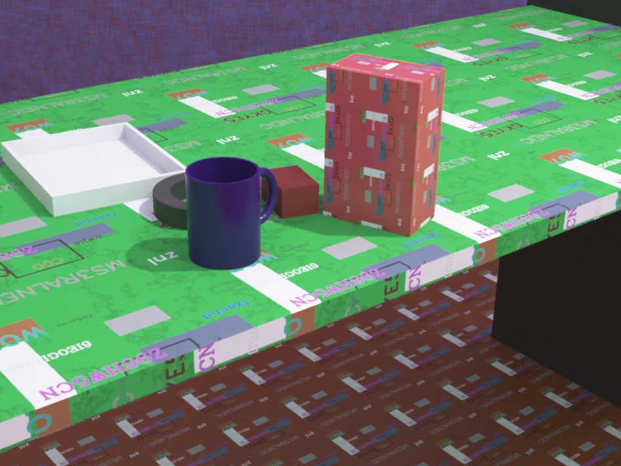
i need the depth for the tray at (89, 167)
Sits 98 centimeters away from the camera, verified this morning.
That's given as 98 centimeters.
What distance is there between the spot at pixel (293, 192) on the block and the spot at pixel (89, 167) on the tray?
Straight line: 22.2 centimeters.
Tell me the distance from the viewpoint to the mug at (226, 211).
The camera is 77.5 centimeters from the mug at (226, 211).
